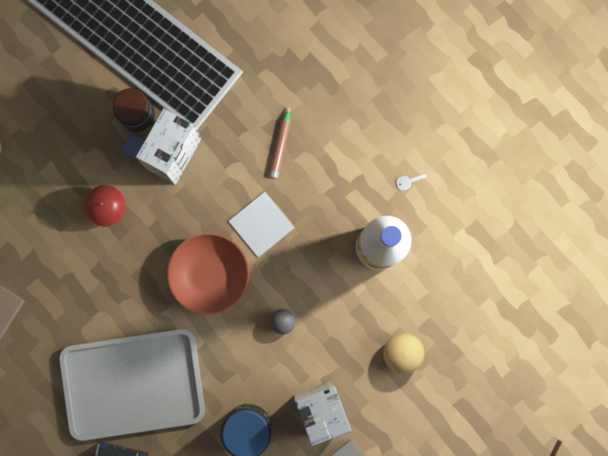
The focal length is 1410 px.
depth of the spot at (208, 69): 7.7 feet
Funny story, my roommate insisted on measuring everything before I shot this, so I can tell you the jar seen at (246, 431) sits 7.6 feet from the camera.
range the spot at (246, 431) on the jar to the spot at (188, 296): 0.9 feet
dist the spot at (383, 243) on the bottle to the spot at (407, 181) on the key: 1.1 feet
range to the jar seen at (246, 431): 7.6 feet
